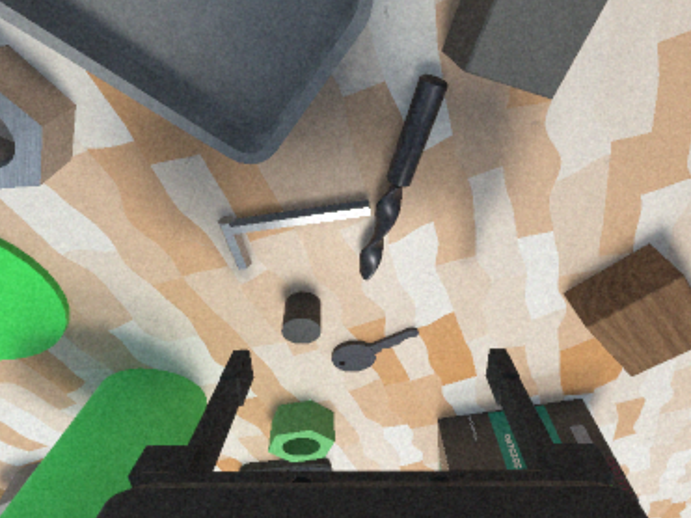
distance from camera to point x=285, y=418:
254 millimeters
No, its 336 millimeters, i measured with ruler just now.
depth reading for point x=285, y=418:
336 millimeters
